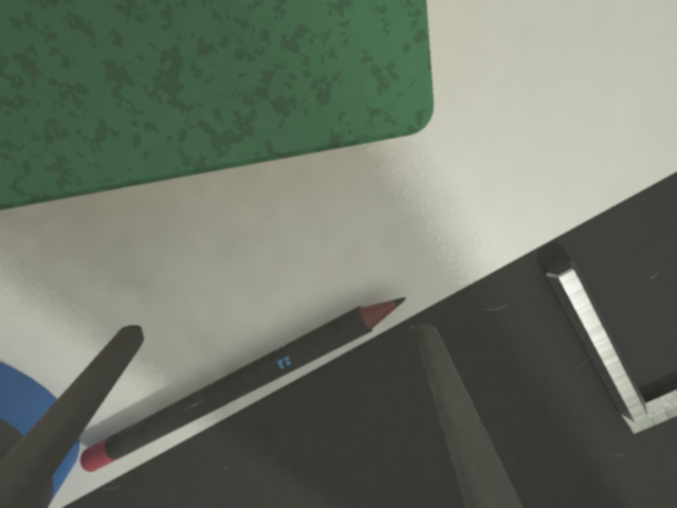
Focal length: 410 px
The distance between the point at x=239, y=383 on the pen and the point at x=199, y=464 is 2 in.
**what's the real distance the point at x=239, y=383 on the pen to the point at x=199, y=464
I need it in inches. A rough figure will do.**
2 in.

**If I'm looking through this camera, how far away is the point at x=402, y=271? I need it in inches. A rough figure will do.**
4 in.

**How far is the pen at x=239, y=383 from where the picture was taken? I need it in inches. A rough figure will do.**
5 in.

